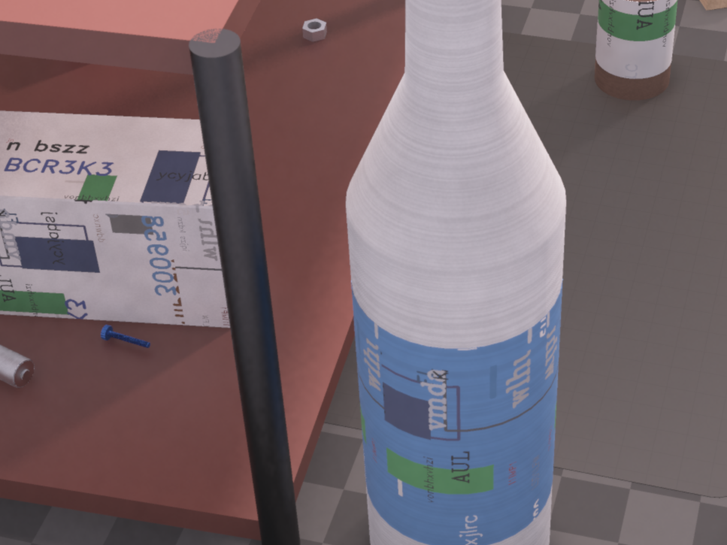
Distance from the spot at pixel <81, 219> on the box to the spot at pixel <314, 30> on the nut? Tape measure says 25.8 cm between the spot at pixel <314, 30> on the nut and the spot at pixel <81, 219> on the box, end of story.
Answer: 25.8 cm
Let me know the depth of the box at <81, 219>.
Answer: 71.8 cm
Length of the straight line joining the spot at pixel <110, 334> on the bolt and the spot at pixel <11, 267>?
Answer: 5.5 cm
